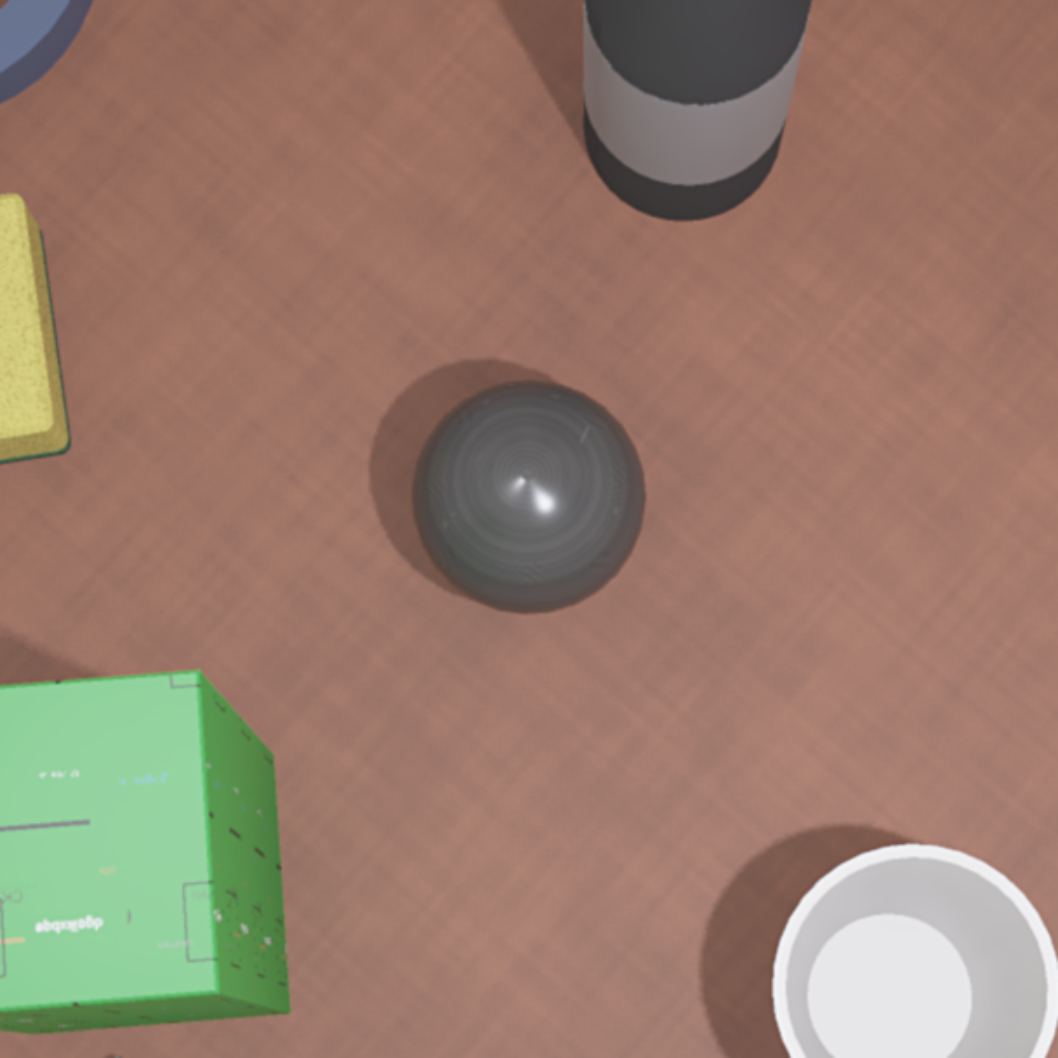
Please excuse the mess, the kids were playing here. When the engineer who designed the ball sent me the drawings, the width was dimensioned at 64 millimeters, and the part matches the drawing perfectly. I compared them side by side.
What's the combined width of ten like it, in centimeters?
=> 64
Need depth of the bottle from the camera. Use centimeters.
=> 79.7
